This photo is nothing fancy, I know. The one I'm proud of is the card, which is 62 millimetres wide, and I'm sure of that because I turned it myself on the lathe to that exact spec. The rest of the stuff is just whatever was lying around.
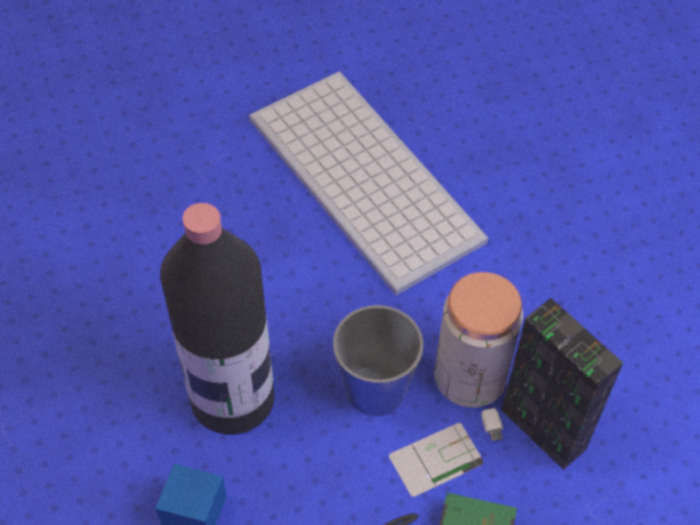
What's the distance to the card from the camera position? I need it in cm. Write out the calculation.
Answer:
True size = 6.2 cm (given)
Opposite edges: (426, 437), (446, 480)
Size in pixels = √((446 - 426)² + (480 - 437)²) = 47 px
Focal length ≈ 1170 px
Distance from the camera = focal length · true size / size in pixels = 1170 · 6.2 / 47 = 154.3 cm
